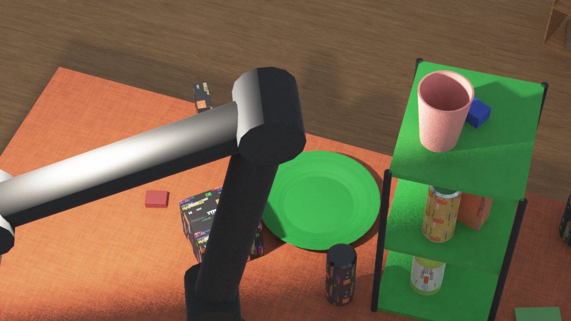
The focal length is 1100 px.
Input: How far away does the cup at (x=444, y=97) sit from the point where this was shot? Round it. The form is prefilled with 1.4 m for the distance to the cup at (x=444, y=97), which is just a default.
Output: 1.7 m.
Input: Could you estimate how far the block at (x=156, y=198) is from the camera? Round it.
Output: 2.1 m.
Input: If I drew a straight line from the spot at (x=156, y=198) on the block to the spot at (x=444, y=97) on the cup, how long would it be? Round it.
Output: 0.7 m.
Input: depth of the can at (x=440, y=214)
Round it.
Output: 1.8 m.
